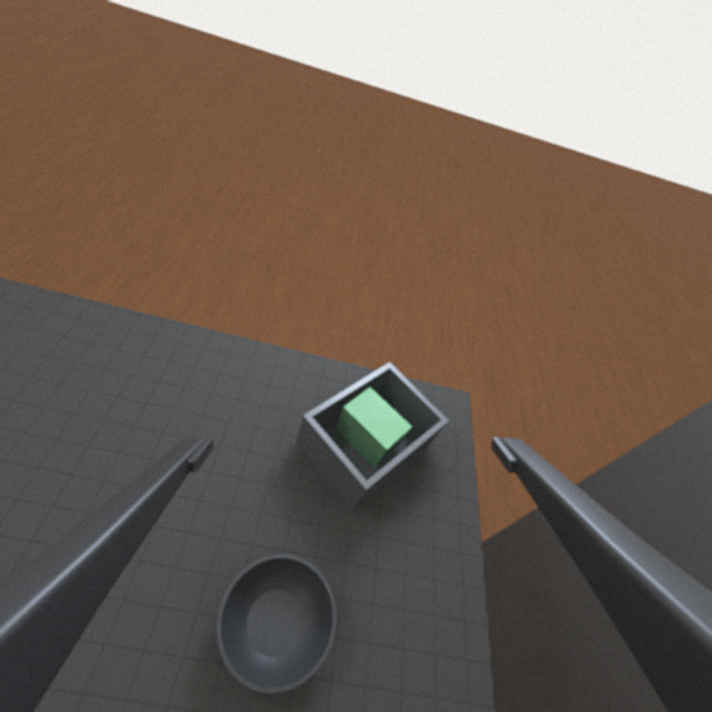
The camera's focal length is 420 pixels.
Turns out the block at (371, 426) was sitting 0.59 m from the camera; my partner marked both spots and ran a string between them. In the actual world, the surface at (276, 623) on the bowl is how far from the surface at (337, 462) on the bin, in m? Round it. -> It comes to 0.19 m.
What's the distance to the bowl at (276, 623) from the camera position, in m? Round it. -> Depth: 0.47 m.
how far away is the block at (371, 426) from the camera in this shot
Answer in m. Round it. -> 0.59 m.
